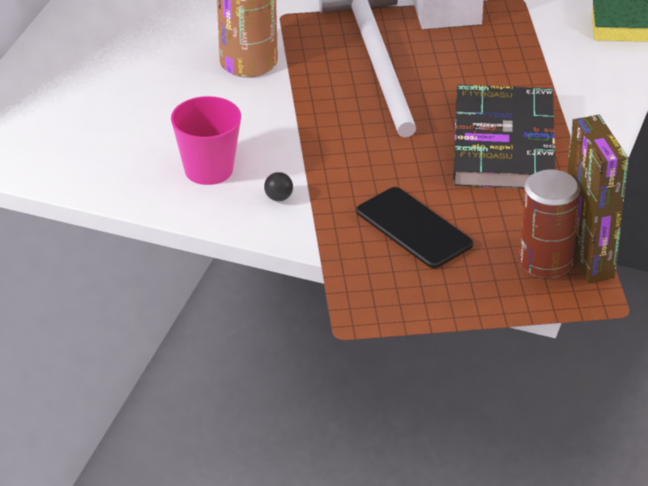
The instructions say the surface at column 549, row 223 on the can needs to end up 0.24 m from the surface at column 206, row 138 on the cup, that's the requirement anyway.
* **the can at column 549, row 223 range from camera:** 2.42 m.
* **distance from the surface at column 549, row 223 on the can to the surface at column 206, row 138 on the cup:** 0.45 m.
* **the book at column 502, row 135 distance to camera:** 2.66 m.
